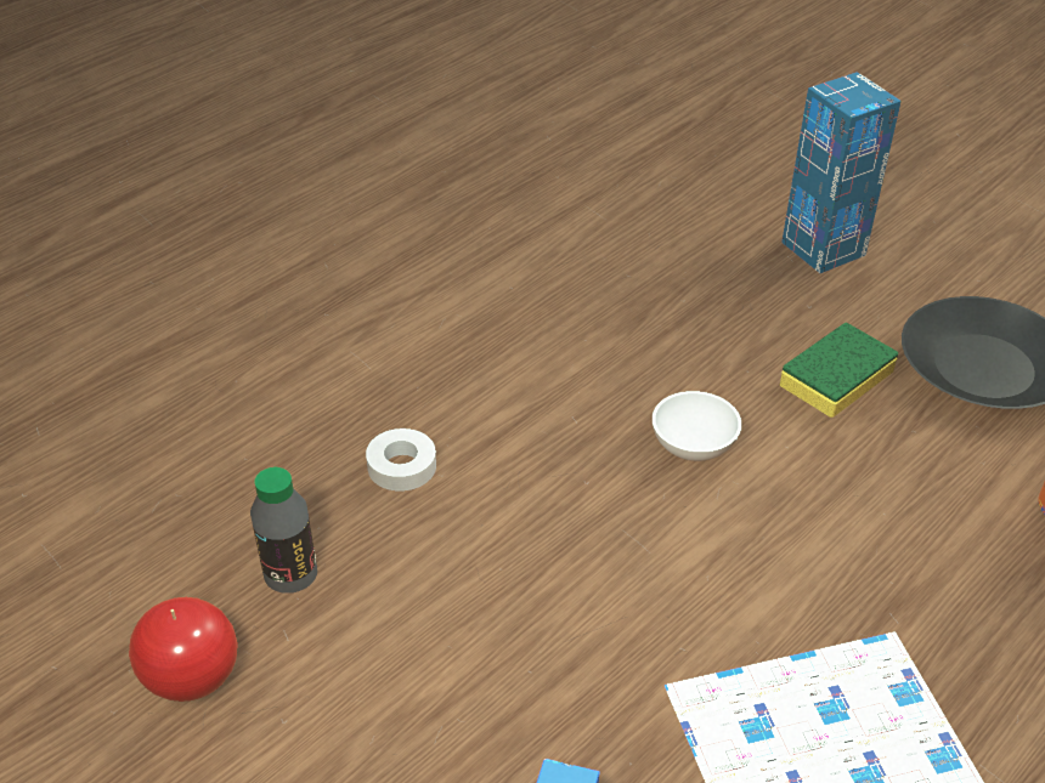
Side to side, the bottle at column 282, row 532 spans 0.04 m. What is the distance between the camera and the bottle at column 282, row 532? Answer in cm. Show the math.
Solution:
True size = 4.0 cm (given)
Edge pixels: (255, 535), (309, 524)
Size in the image = √((309 − 255)² + (535 − 524)²) = 55 px
Focal length ≈ 1340 px
Distance from the camera = focal length × true size ÷ size in the image = 1340 × 4.0 ÷ 55 = 97.5 cm
